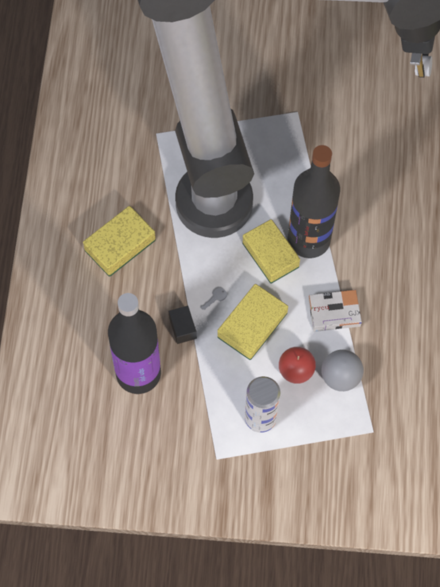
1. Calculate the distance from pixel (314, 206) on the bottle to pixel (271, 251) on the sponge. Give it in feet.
They're about 0.6 ft apart.
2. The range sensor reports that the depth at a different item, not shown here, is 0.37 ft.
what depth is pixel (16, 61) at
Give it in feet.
Maybe 11.5 ft.
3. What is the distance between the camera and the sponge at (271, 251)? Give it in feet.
Estimated at 7.4 ft.
